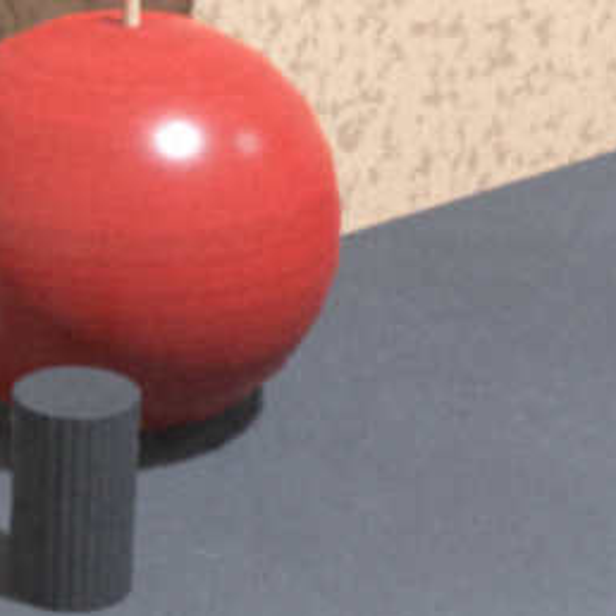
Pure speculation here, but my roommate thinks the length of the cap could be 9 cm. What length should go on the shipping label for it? 3.4 cm
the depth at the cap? 34.6 cm
